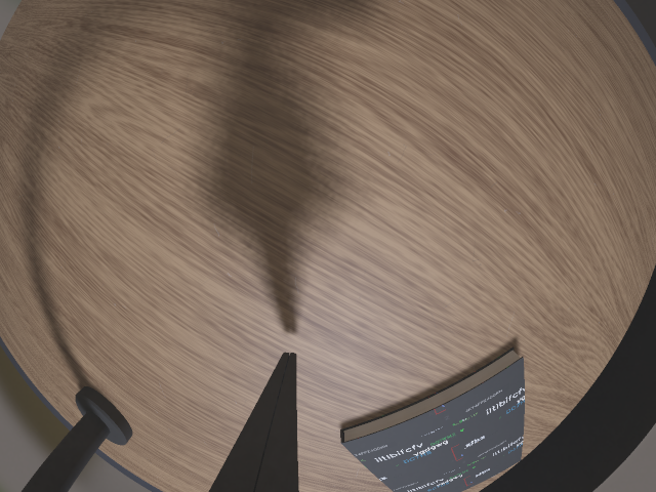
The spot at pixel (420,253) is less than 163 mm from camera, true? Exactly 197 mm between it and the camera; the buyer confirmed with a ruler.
No.
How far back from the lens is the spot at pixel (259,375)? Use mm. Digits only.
224
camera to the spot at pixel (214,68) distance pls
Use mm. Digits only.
166
